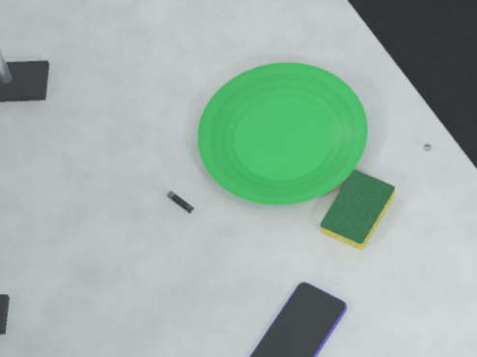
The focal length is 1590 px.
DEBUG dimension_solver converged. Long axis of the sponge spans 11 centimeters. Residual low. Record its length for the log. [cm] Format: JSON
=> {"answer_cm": 11}
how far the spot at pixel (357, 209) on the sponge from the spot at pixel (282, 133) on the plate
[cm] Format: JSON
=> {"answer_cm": 19}
